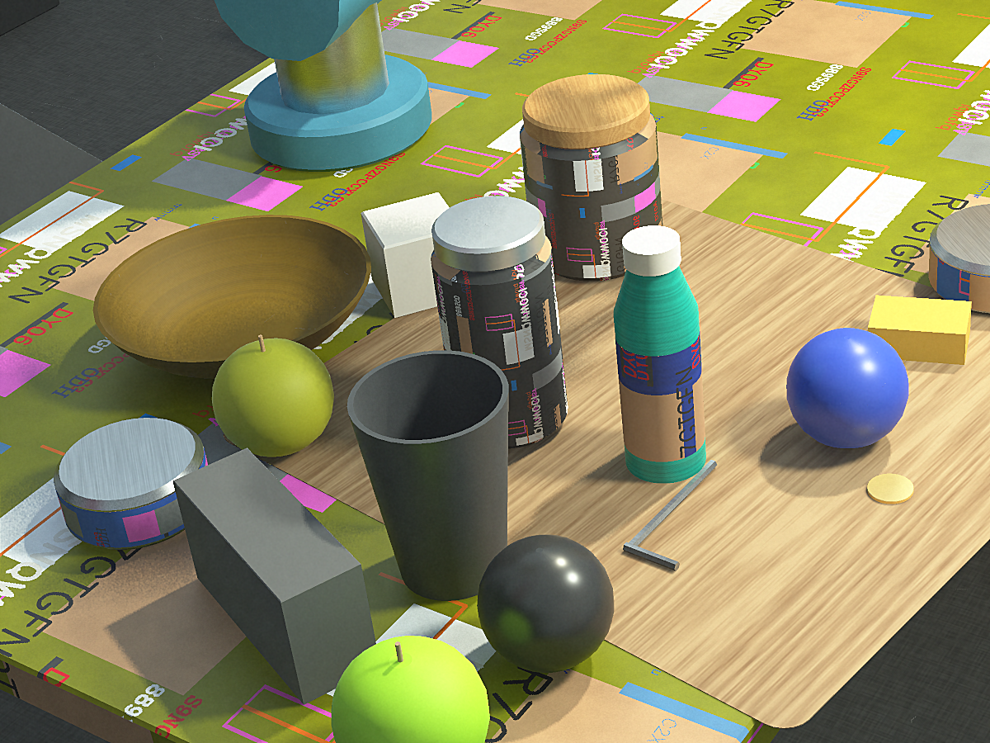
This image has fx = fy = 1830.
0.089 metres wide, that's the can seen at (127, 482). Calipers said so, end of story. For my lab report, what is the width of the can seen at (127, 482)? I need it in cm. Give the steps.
Physical span = 8.9 cm (given)
No estimate is needed, so the answer is 8.9 cm.
